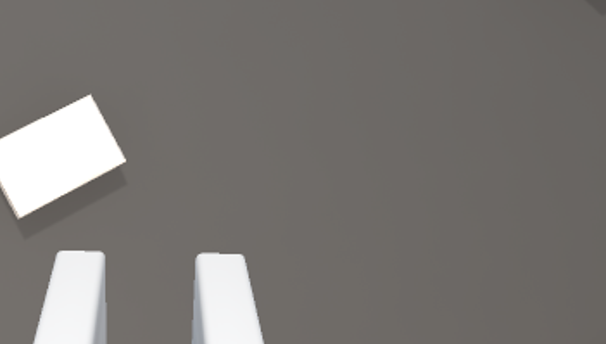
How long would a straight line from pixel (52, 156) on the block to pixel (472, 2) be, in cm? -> 15.7 cm.
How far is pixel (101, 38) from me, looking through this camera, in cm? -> 22 cm.
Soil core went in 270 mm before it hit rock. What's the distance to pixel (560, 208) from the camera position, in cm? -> 28.1 cm.
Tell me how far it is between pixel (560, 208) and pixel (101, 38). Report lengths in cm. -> 16.7 cm.
